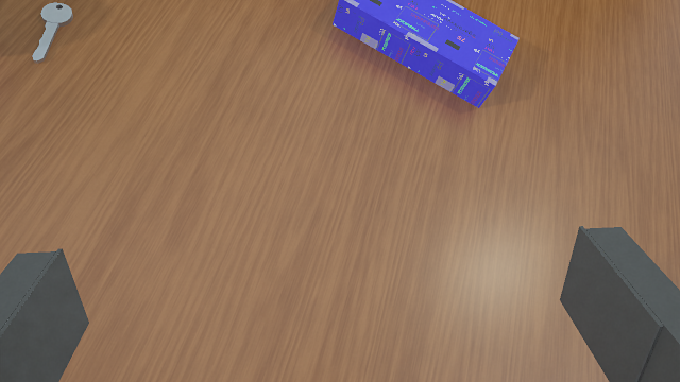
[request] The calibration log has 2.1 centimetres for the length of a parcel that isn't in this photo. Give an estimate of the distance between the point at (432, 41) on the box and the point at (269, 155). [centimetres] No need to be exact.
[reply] 15 centimetres
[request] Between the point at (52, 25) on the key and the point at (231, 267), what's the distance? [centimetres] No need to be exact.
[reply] 20 centimetres
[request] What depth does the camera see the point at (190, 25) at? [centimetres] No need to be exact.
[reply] 36 centimetres
